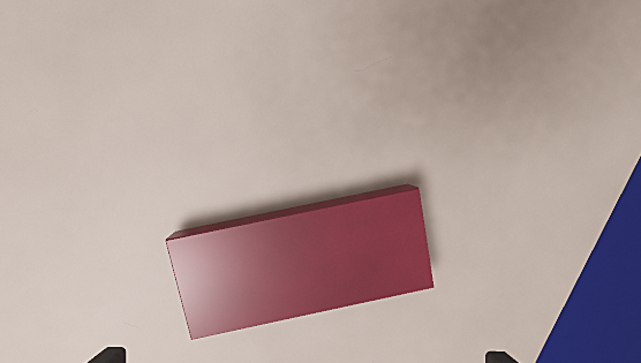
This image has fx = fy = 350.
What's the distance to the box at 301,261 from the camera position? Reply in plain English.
That's 199 mm.
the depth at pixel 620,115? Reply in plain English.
Looks like 233 mm.
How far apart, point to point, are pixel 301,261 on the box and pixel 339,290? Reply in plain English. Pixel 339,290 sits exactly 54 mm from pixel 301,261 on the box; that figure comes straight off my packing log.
I'll go with the given 54 mm.
